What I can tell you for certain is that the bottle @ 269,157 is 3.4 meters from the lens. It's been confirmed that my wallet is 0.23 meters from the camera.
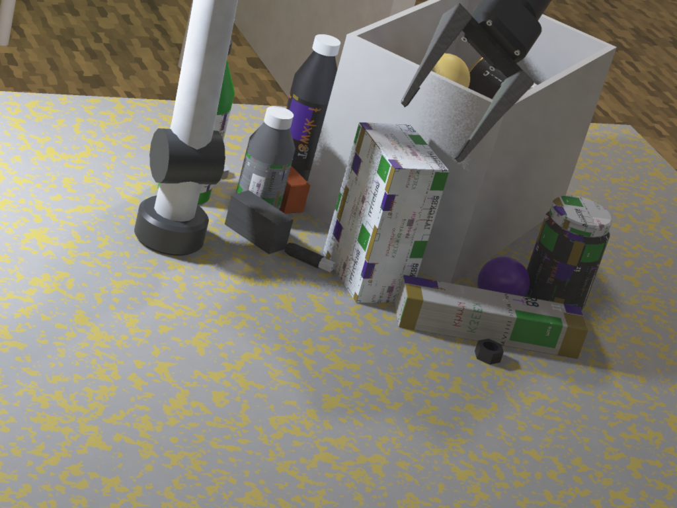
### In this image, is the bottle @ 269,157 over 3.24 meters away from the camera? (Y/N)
Y

